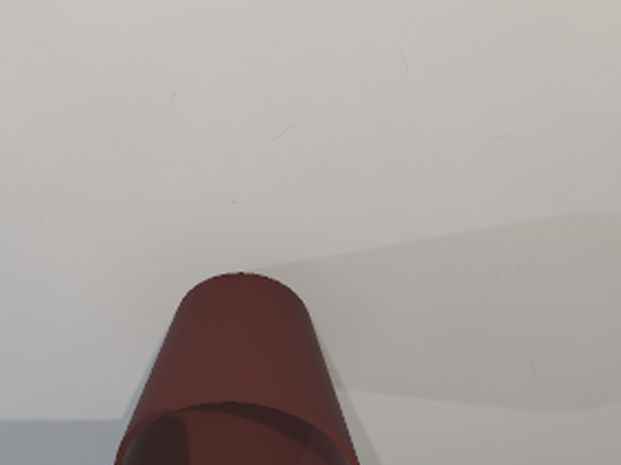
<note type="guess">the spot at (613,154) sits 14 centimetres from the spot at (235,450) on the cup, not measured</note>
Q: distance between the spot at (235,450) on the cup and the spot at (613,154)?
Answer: 19 centimetres
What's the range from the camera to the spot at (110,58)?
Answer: 26.6 centimetres
